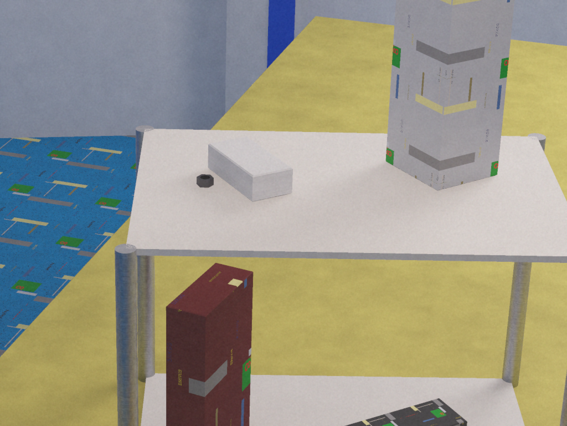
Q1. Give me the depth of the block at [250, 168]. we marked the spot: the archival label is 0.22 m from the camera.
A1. 1.26 m.

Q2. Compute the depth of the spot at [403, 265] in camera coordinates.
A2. 1.75 m.

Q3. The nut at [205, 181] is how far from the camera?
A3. 1.28 m.

